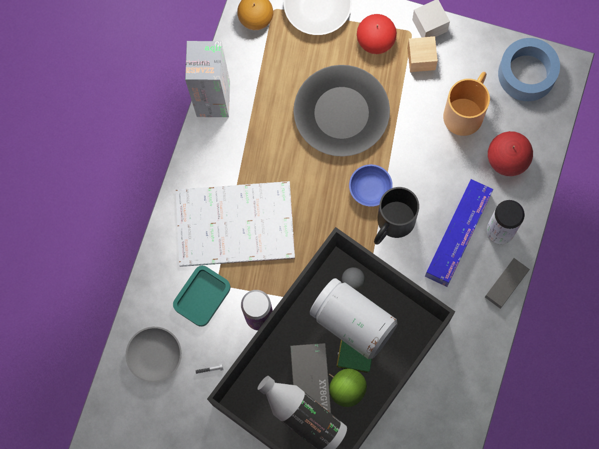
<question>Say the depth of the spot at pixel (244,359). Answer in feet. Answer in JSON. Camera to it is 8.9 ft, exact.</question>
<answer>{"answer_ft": 8.9}</answer>
